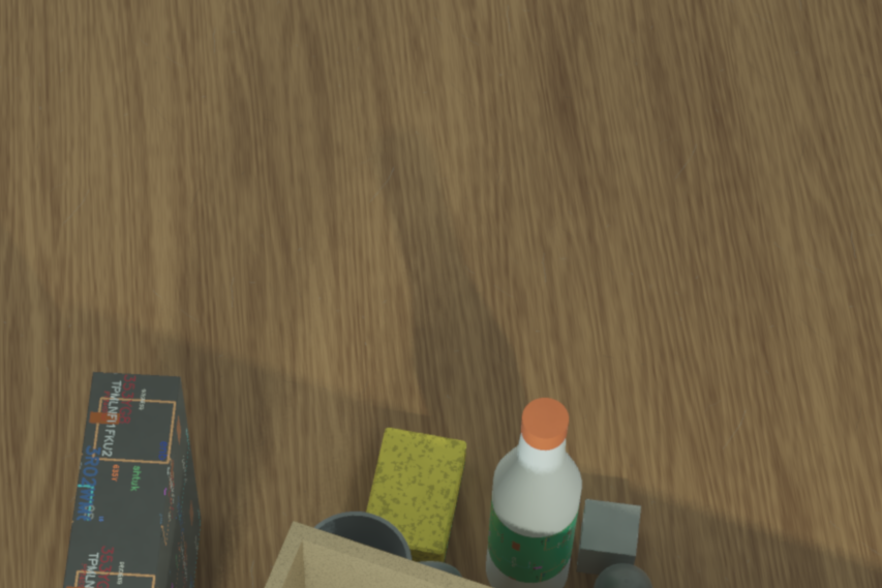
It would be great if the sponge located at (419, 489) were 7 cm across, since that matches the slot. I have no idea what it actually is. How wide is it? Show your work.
Distance from the camera ≈ 177.9 cm
Opposite edges: (372, 487), (455, 504)
Size in the image = √((455 − 372)² + (504 − 487)²) = 85 px
Focal length ≈ 2450 px
True size = distance from the camera × size in the image ÷ focal length = 177.9 × 85 ÷ 2450 = 6.2 cm
